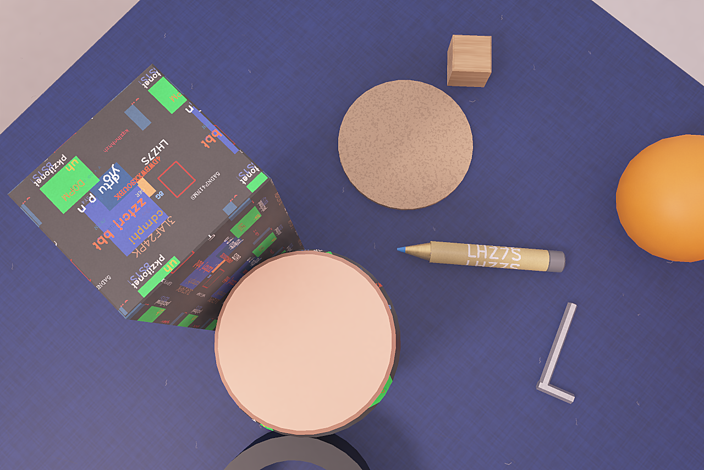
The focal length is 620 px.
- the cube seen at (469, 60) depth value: 16.5 in.
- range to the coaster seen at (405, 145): 17 in.
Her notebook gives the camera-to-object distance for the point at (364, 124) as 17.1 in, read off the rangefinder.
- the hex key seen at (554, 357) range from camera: 15.9 in.
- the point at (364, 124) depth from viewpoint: 17.1 in.
